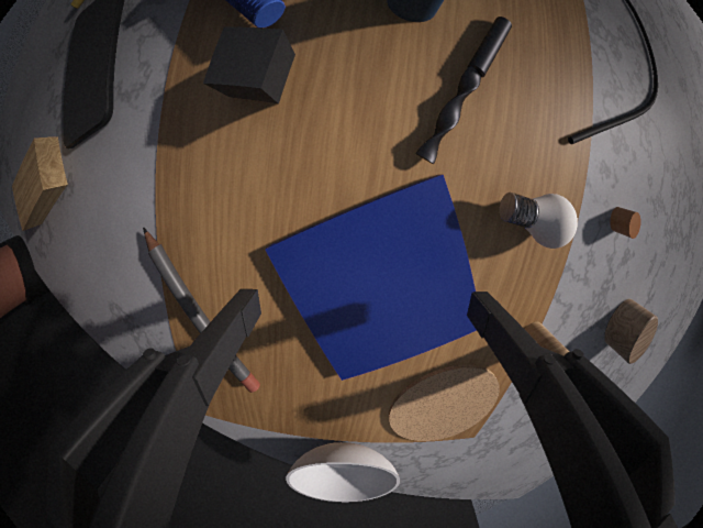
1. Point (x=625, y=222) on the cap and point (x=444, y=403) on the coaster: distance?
approximately 209 mm
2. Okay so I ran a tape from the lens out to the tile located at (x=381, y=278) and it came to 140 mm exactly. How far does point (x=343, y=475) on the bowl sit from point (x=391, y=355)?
approximately 173 mm
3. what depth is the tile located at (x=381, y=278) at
140 mm
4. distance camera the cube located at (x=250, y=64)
approximately 83 mm
